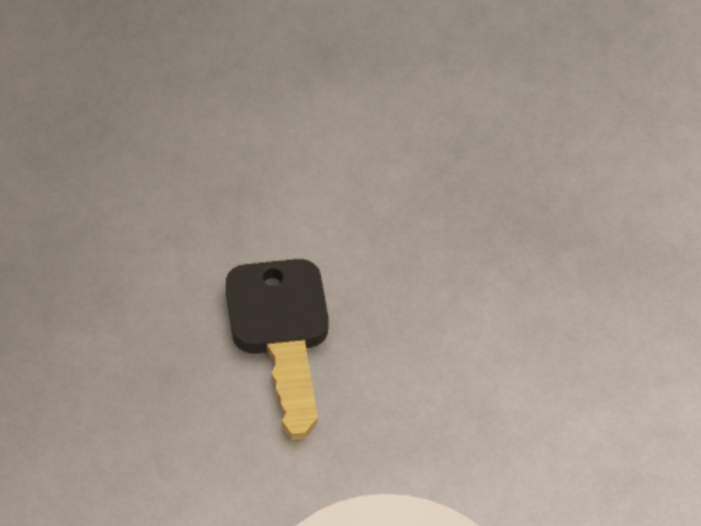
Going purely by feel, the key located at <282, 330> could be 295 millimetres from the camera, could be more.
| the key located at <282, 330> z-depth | 462 millimetres |
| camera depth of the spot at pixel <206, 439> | 451 millimetres |
